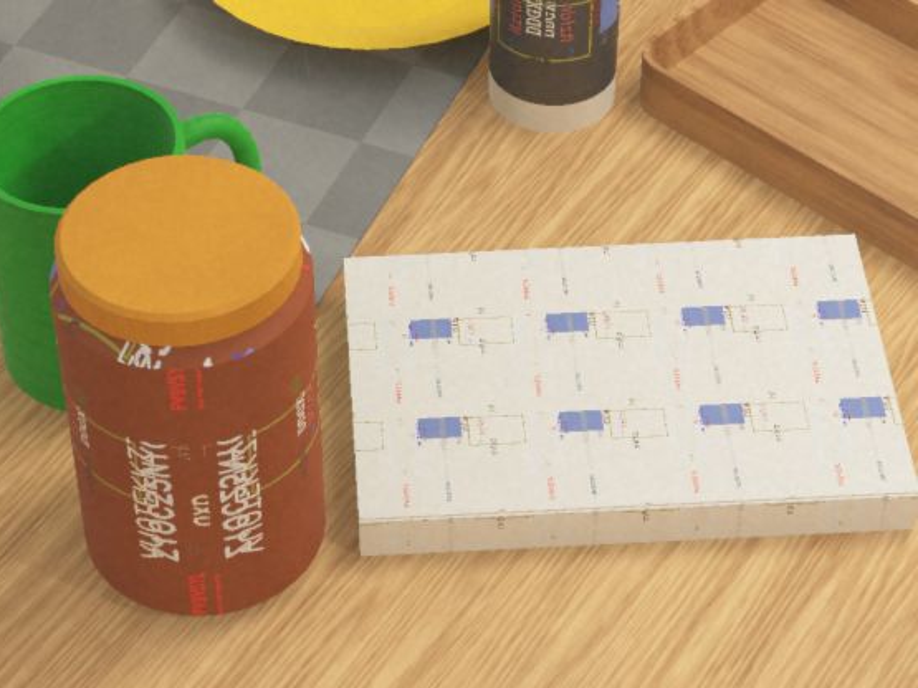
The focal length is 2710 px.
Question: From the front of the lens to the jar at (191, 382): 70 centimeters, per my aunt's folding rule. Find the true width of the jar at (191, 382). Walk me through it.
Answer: Depth: about 70.0 cm (from the question)
Edges: (65, 392), (318, 379)
Apparent size = sqrt((318 - 65)^2 + (392 - 379)^2) = 253 px
Actual size = depth * apparent size / focal length = 70.0 * 253 / 2710 = 6.5 cm
